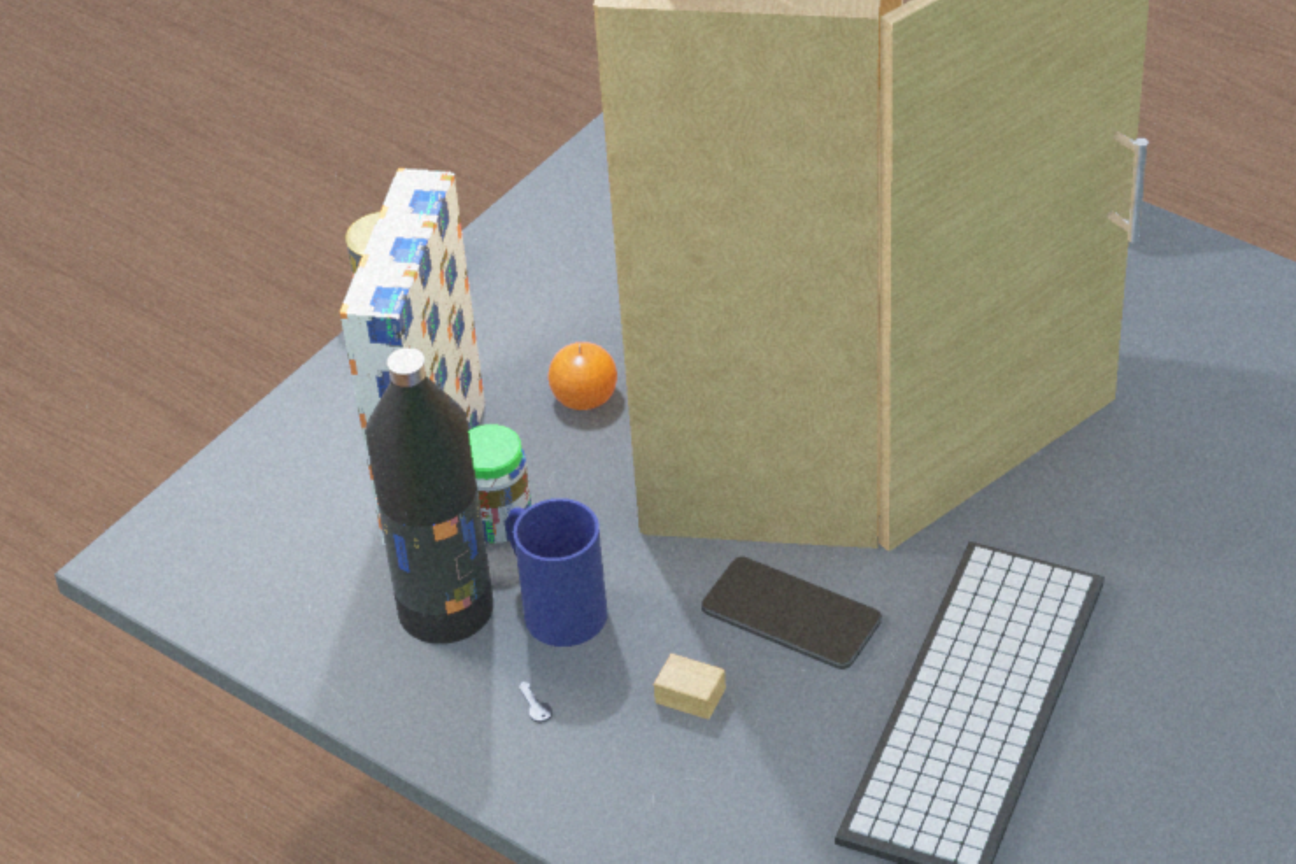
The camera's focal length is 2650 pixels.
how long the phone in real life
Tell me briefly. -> 0.15 m end to end.
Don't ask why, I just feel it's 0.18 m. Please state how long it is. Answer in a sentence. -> My estimate is 0.15 m.
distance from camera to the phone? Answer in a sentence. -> Its depth is about 2.41 m.
